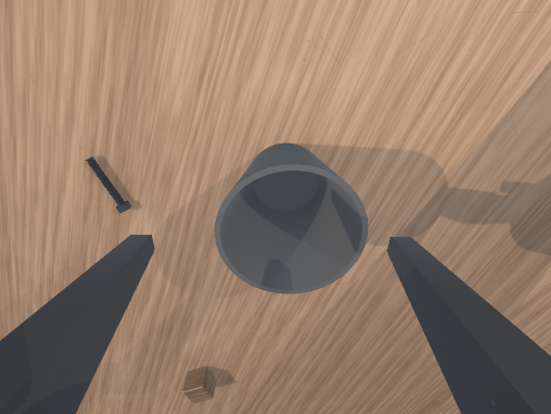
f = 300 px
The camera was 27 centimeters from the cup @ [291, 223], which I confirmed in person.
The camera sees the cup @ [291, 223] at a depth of 27 centimeters.
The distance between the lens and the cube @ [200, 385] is 37.9 centimeters.
